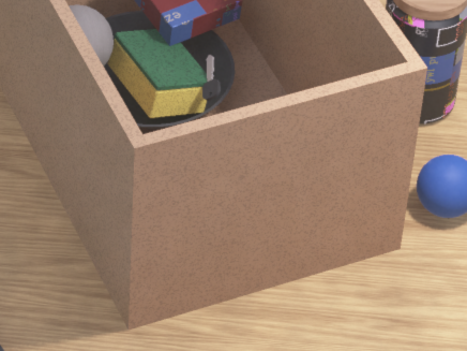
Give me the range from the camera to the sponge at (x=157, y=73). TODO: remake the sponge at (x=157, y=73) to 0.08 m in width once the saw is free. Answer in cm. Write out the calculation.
Real size: about 6.8 cm
Edges: (131, 94), (186, 50)
Size in pixels = sqrt((186 - 131)^2 + (94 - 50)^2) = 70 px
Focal length: about 2360 px
Depth = focal length * real size / size in pixels = 2360 * 6.8 / 70 = 229.3 cm
